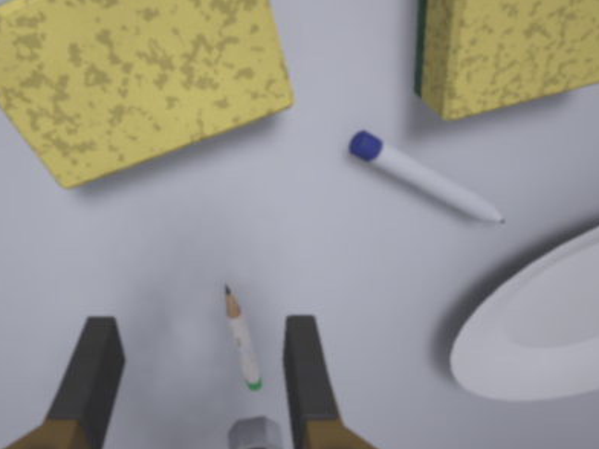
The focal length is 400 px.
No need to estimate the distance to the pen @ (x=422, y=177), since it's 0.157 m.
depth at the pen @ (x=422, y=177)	0.157 m
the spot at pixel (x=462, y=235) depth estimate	0.195 m
